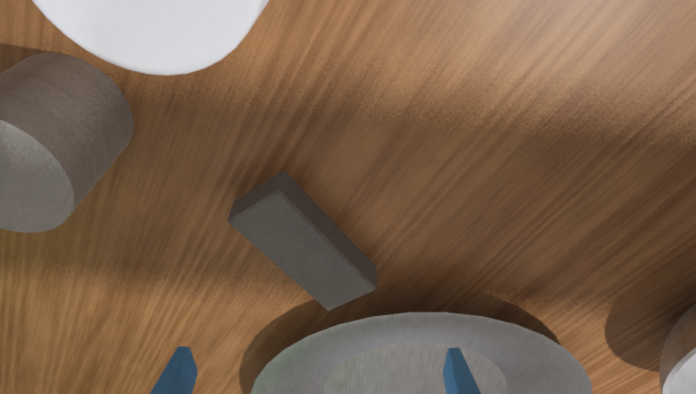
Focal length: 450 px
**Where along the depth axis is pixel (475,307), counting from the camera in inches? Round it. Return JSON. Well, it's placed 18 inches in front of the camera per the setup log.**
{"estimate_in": 18}

